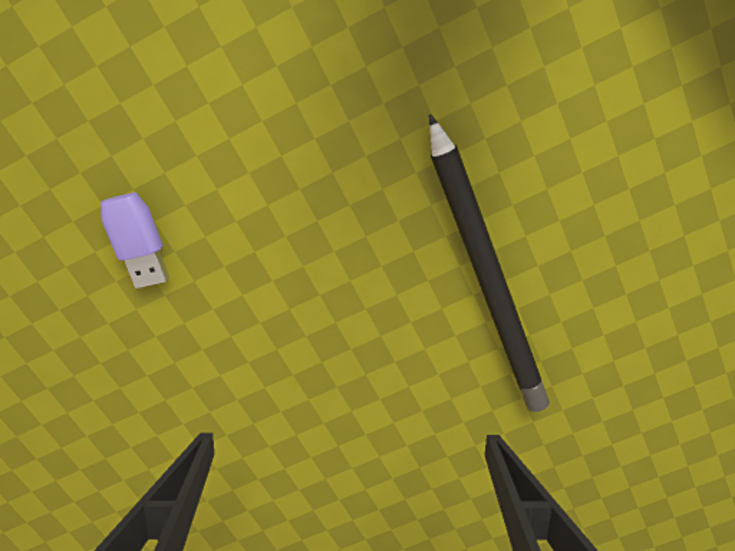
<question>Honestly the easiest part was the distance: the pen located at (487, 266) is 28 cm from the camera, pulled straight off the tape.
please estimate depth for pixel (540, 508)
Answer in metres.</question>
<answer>It's 0.185 metres away.</answer>
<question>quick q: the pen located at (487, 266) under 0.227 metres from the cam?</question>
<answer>Nope</answer>
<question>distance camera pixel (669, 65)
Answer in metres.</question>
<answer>The camera is 0.259 metres from pixel (669, 65).</answer>
